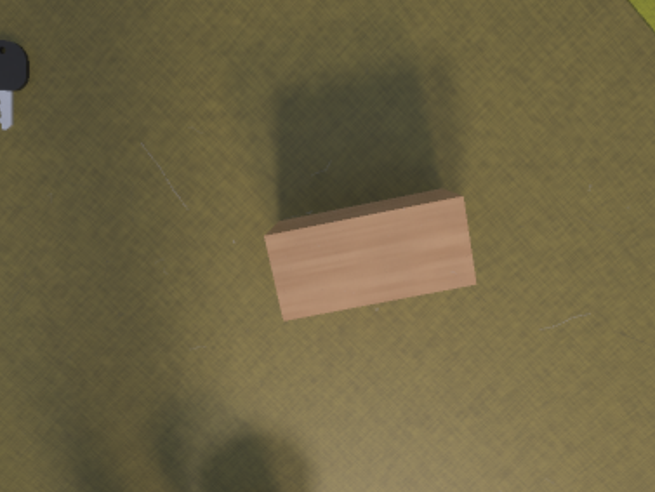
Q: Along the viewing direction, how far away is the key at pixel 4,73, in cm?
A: 35.7 cm.
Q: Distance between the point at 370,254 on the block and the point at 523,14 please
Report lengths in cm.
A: 16.3 cm.
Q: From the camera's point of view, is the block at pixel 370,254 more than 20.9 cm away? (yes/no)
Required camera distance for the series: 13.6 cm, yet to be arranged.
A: Yes.
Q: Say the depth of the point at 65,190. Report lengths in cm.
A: 36.9 cm.
